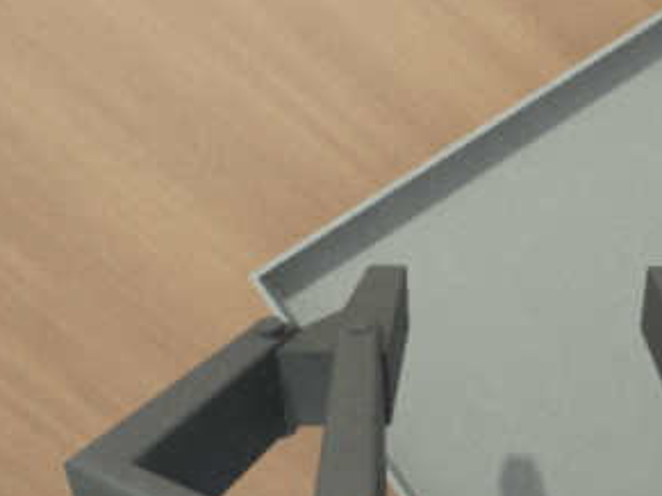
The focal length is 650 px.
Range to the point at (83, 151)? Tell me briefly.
That's 216 mm.
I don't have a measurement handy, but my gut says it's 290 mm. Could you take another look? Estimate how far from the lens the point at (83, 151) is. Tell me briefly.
Close to 216 mm.
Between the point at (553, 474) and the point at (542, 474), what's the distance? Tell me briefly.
4 mm or so.
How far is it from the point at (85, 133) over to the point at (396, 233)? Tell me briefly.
About 98 mm apart.
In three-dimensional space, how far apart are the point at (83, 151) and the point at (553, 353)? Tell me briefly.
My estimate is 158 mm.
